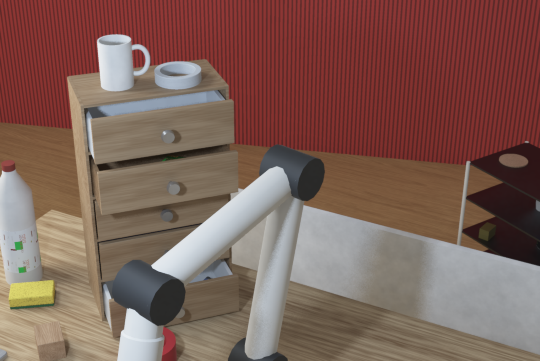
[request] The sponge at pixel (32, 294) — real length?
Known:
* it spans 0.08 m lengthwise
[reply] That's given as 0.08 m.
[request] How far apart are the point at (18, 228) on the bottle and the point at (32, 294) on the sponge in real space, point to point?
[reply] It comes to 0.12 m.
